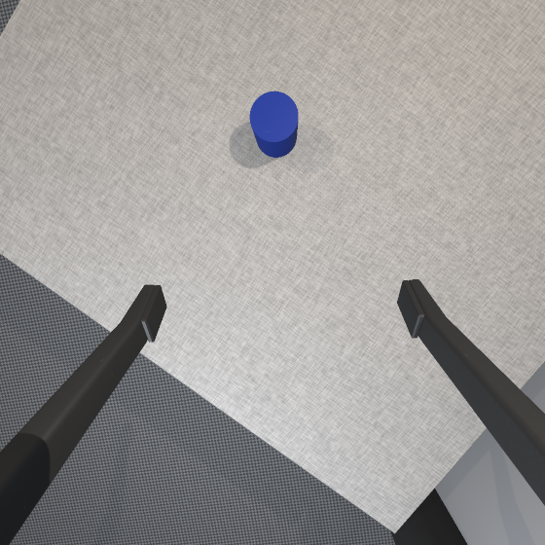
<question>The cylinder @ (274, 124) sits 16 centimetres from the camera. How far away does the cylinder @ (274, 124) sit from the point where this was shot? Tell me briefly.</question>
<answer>That's given as 16 centimetres.</answer>
